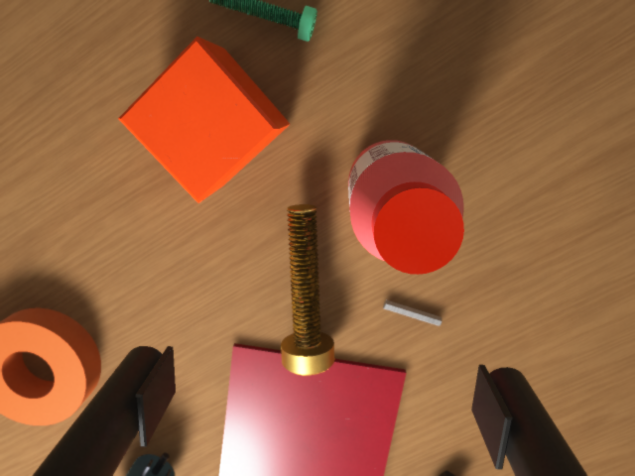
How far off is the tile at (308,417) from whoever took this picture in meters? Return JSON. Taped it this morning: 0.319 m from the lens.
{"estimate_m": 0.319}

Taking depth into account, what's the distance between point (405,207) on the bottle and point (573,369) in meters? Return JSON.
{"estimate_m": 0.211}

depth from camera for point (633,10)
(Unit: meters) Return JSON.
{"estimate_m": 0.246}

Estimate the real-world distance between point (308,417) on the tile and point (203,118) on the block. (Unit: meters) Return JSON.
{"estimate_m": 0.206}

